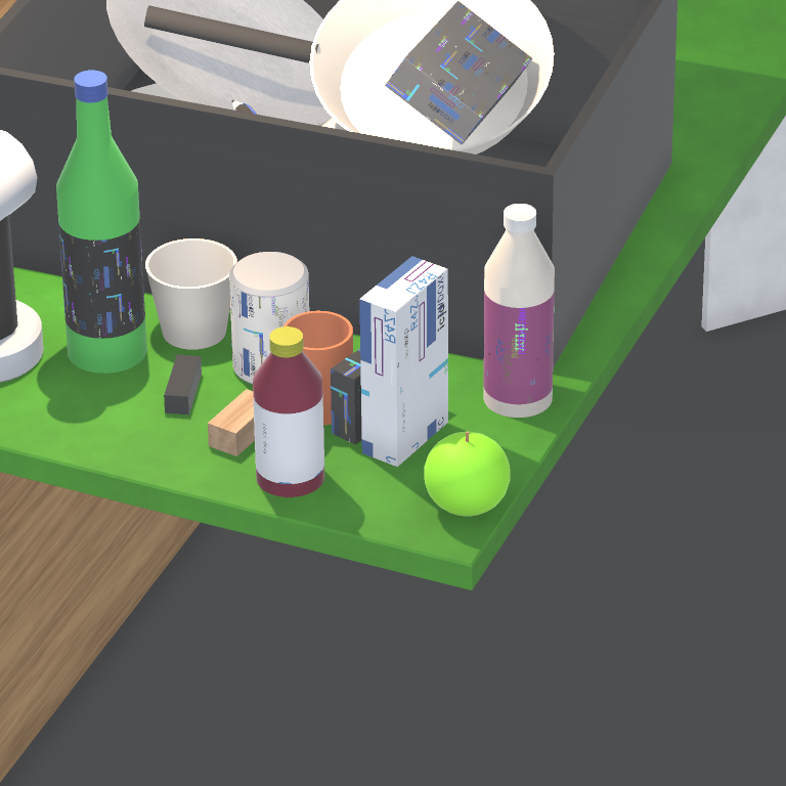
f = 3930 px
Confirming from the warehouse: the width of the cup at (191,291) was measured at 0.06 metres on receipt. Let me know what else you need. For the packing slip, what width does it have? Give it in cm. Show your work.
Physical size = 6.0 cm (given)
So the width is 6.0 cm.
